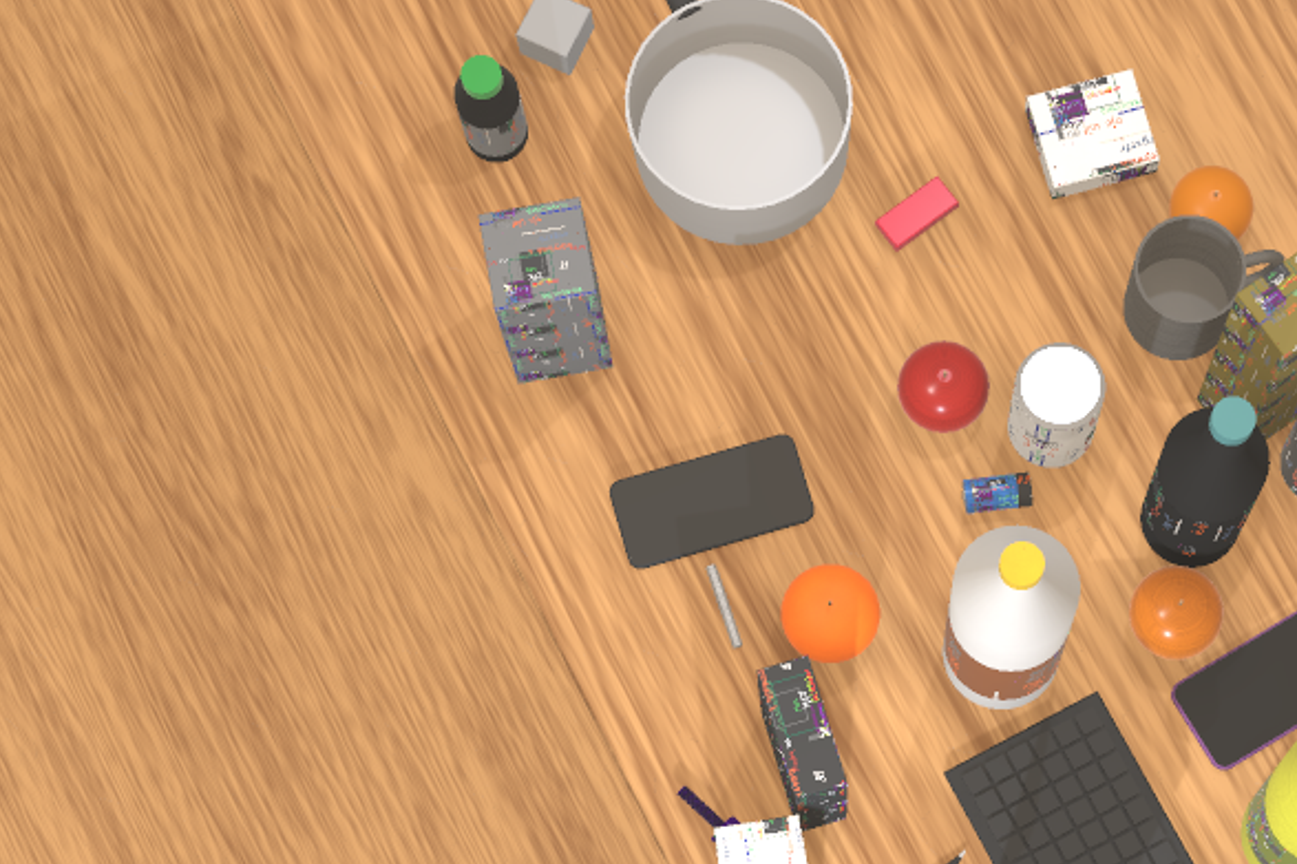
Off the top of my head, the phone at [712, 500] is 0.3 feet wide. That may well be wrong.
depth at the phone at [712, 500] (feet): 9
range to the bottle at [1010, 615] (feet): 8
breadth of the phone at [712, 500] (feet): 0.2
